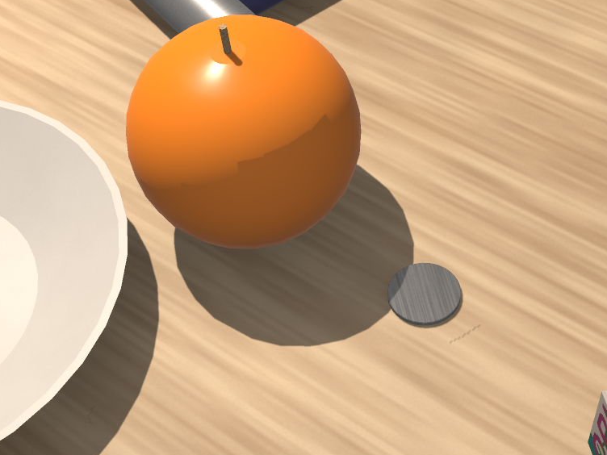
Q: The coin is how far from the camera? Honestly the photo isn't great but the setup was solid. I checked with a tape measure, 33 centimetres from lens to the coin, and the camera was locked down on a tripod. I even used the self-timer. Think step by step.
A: Distance ≈ 33.0 cm (as stated)
So the depth is 33.0 cm.
